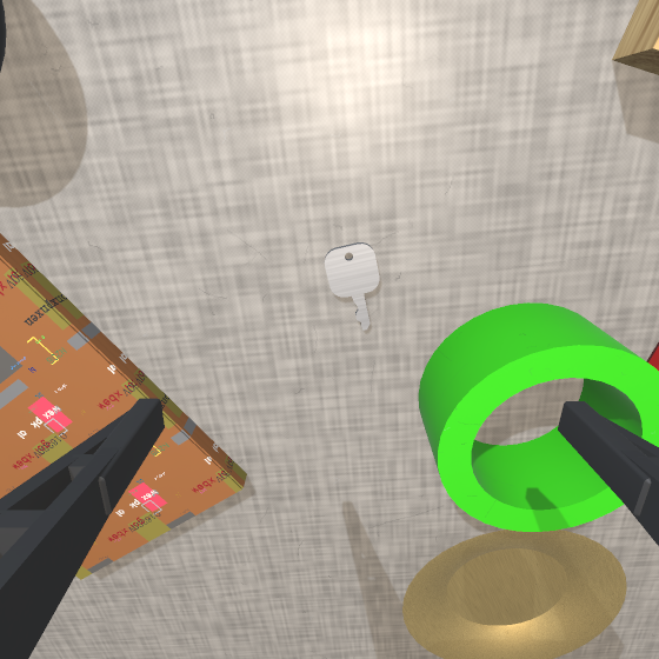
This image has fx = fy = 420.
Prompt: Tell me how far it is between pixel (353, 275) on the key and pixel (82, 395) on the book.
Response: about 15.8 centimeters

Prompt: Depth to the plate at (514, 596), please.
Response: about 30.2 centimeters

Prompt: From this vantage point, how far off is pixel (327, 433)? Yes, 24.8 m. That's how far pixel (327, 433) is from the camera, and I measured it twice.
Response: I think there's been a mix-up: it looks like 24.8 centimeters, not 24.8 m.

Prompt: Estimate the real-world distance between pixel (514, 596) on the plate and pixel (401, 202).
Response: about 29.2 centimeters

